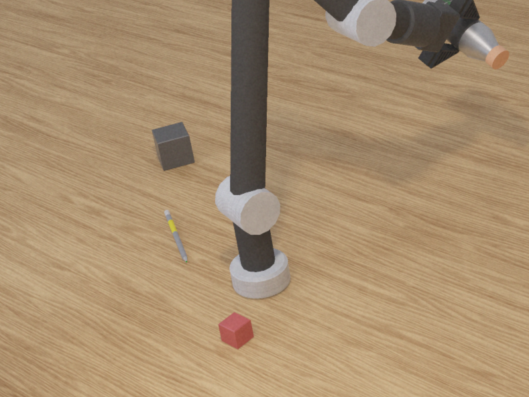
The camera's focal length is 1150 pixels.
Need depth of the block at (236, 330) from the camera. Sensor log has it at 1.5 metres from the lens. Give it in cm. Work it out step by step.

Distance: about 150.0 cm (your figure)
No estimate is needed, so the answer is 150.0 cm.
